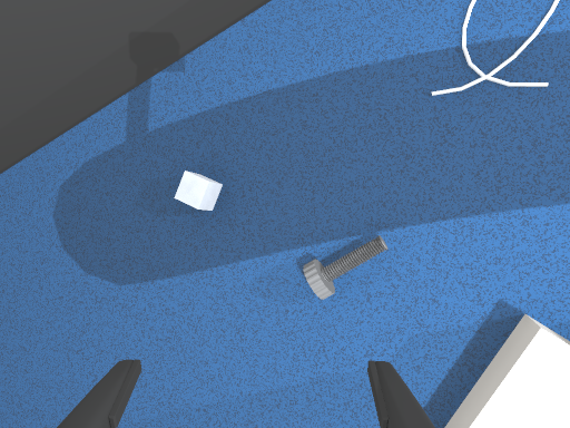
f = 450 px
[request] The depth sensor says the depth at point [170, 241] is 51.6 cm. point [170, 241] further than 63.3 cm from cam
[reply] No
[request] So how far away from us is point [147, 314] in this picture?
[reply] 52.2 cm
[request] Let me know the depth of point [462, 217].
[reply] 41.9 cm
